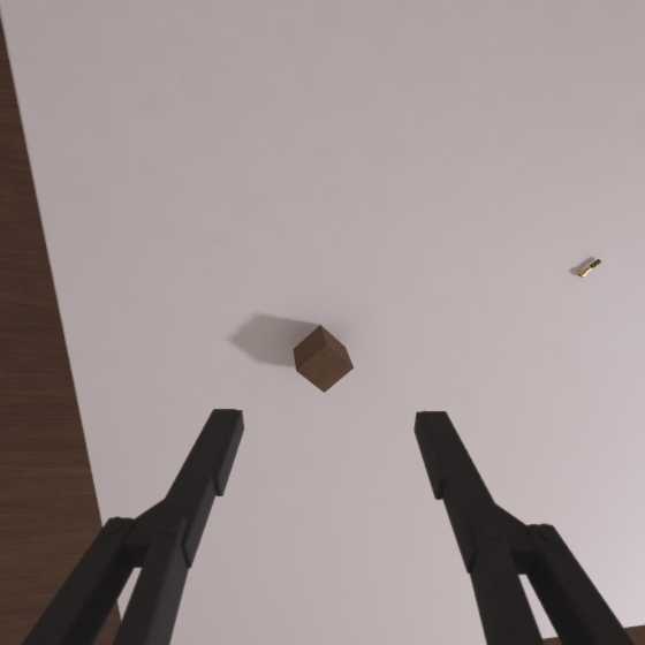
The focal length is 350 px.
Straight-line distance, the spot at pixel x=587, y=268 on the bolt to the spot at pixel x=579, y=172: 8.2 cm.
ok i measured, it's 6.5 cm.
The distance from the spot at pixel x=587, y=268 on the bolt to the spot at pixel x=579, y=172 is 6.5 cm.
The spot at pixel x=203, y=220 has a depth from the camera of 18.6 cm.
